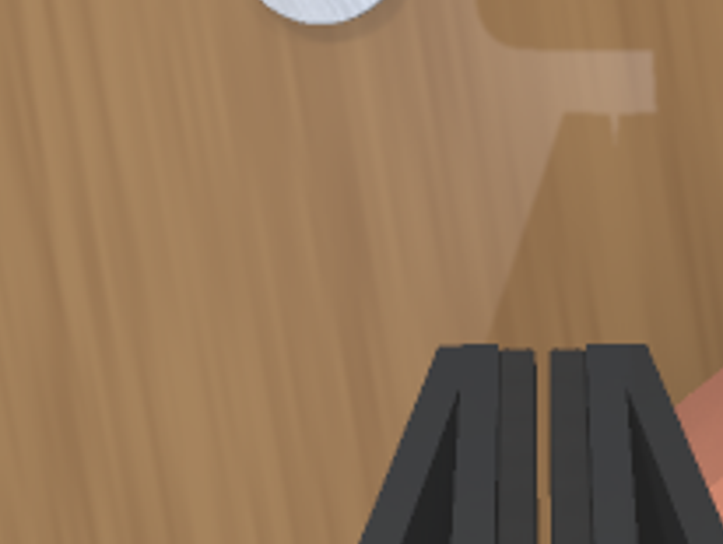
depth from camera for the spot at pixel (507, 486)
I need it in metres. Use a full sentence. Measured from the camera, the spot at pixel (507, 486) is 0.077 m away.
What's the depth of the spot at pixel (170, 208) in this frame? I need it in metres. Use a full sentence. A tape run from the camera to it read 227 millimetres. The camera sees the spot at pixel (170, 208) at a depth of 0.227 m.
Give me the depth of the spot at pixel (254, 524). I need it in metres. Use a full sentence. The scene depth at the spot at pixel (254, 524) is 0.233 m.
